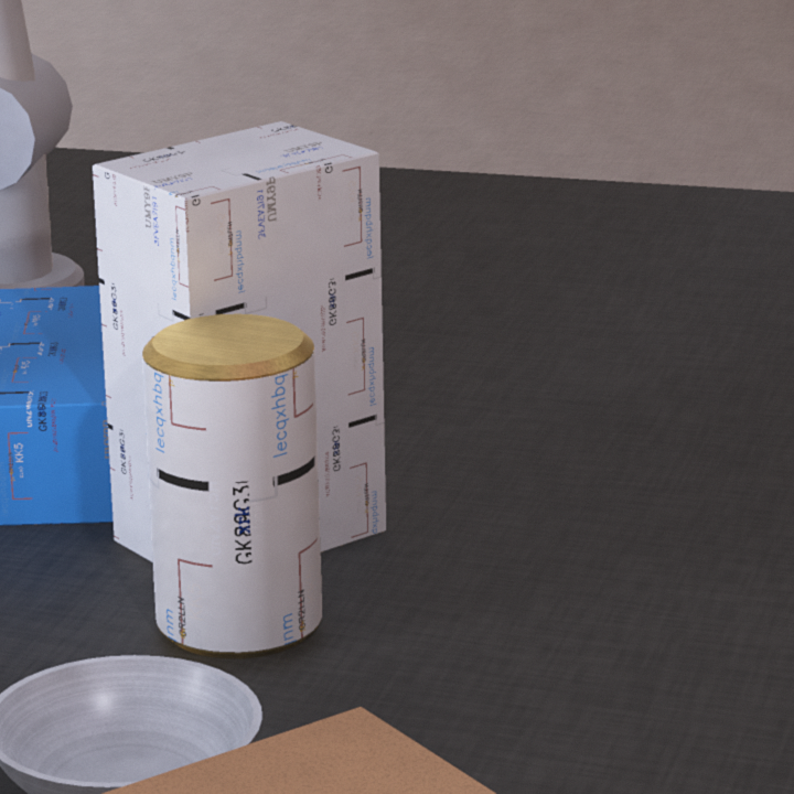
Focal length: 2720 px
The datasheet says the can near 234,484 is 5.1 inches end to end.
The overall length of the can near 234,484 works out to 5.1 inches.
